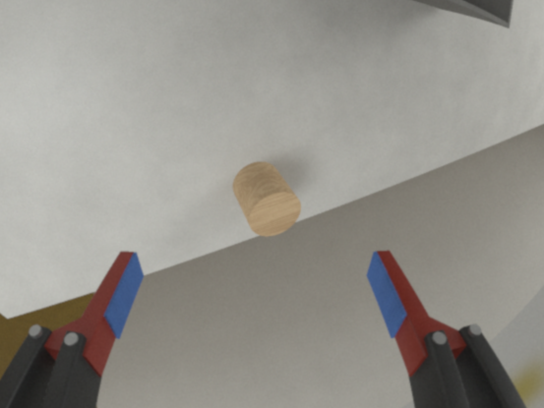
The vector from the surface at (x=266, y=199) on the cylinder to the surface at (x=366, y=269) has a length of 354 mm.
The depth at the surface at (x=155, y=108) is 172 mm.
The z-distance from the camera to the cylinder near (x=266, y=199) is 197 mm.
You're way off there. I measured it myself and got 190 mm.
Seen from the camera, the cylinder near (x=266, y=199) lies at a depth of 190 mm.
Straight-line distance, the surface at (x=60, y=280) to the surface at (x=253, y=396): 283 mm.
